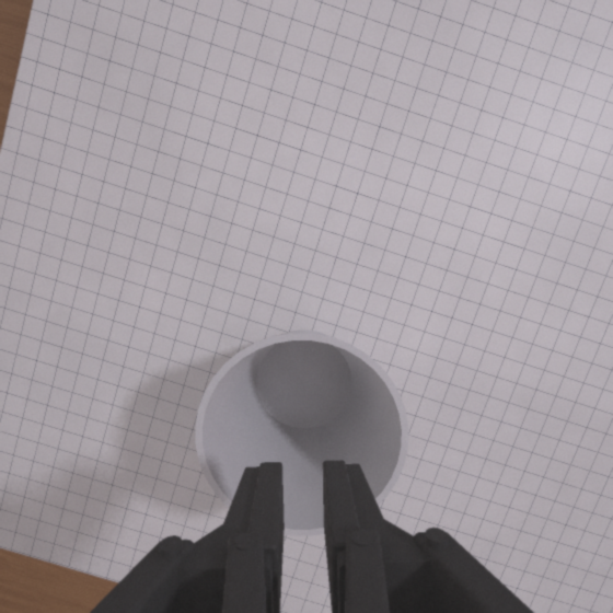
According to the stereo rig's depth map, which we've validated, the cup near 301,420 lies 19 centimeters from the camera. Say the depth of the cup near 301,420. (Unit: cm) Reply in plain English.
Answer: The camera is 19 centimeters from the cup near 301,420.
